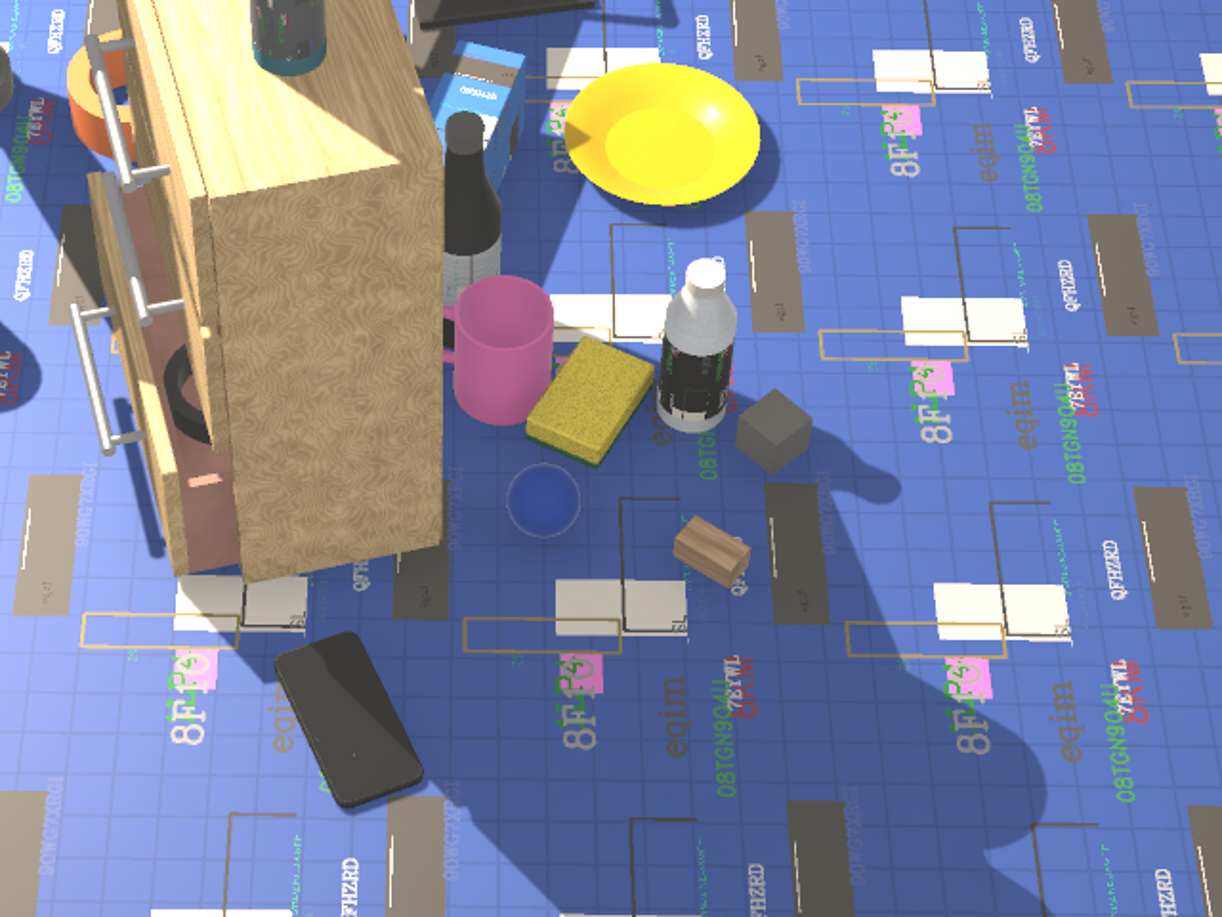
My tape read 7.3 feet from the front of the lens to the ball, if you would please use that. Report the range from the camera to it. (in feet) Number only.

7.3

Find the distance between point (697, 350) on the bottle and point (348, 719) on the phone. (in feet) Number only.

1.3

